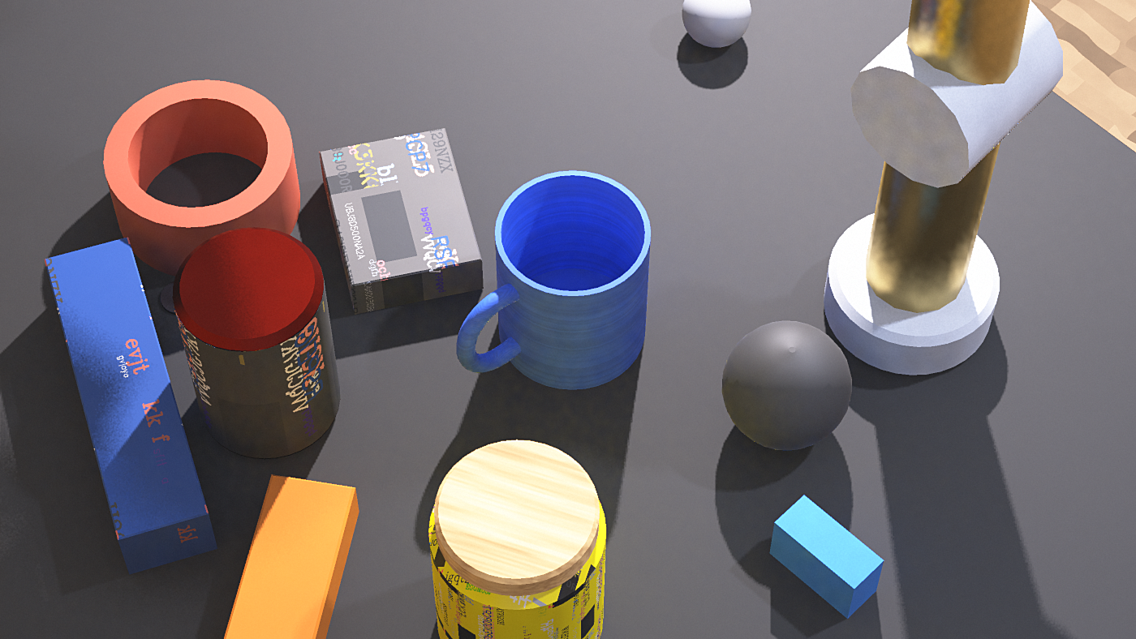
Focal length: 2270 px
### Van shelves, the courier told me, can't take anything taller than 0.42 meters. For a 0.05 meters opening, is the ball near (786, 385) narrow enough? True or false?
False.

